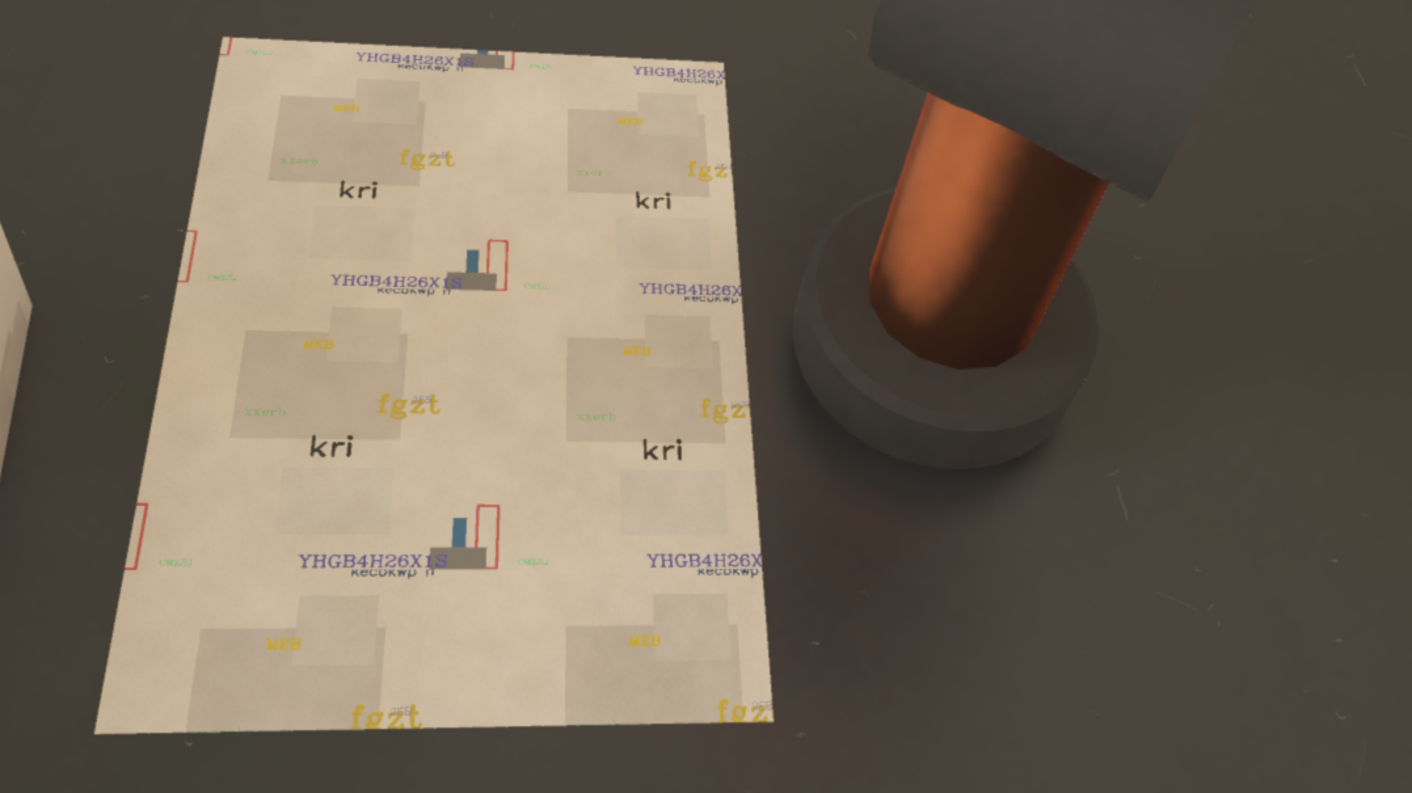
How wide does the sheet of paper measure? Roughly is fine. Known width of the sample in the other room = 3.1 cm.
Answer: 21 cm
